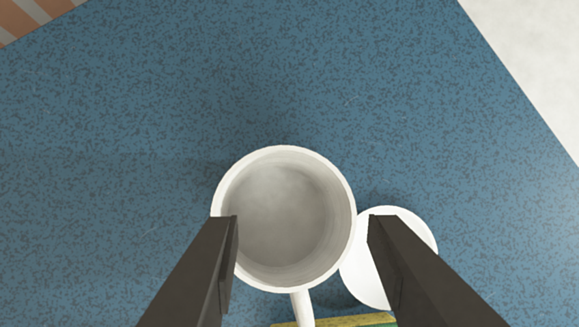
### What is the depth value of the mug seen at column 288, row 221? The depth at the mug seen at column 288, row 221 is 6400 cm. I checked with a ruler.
It looks closer to 34.2 cm, so I'd double-check that 6400 cm.

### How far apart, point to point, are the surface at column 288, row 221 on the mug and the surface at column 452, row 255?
About 14.6 cm, straight-line.

